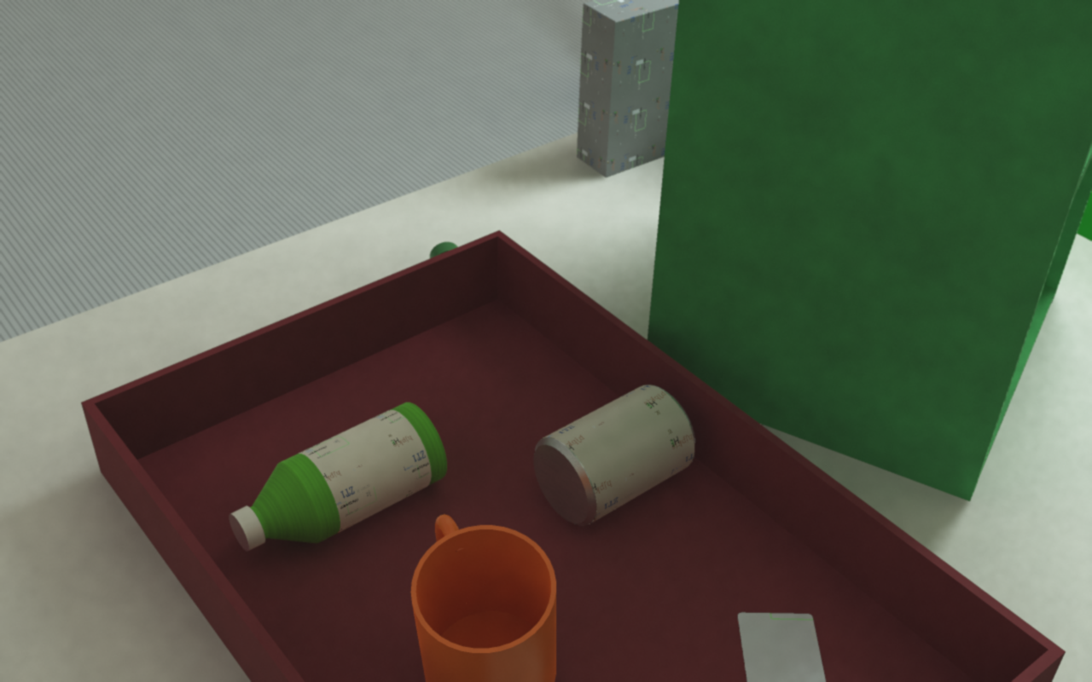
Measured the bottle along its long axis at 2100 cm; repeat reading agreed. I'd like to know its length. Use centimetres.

Roughly 16.6 cm. The 2100 cm figure must have the wrong number or unit.

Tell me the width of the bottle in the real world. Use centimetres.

It's about 6.5 cm across.

